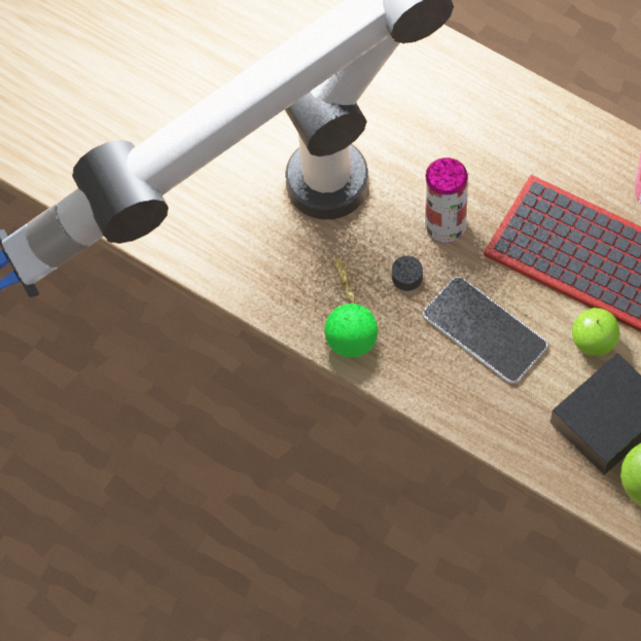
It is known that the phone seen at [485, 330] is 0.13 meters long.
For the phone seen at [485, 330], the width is 0.06 meters.
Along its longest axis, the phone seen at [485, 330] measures 0.13 meters.
